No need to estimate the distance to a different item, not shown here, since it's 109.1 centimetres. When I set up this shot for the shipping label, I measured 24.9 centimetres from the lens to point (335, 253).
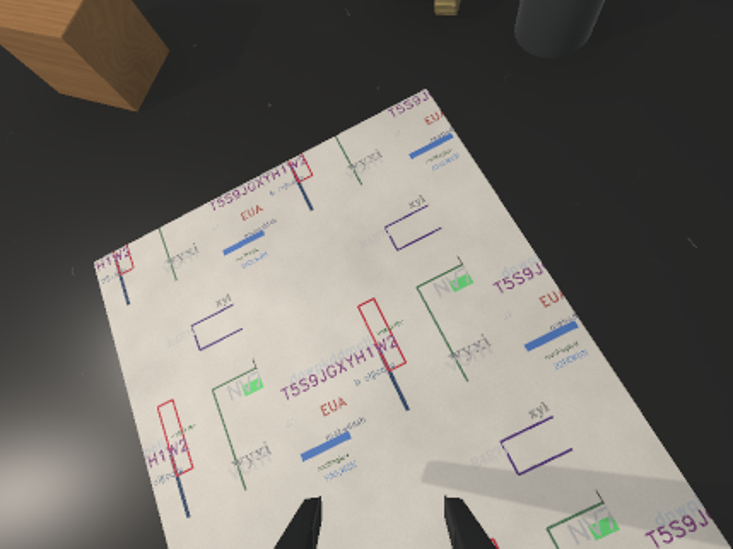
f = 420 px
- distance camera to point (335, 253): 24.9 centimetres
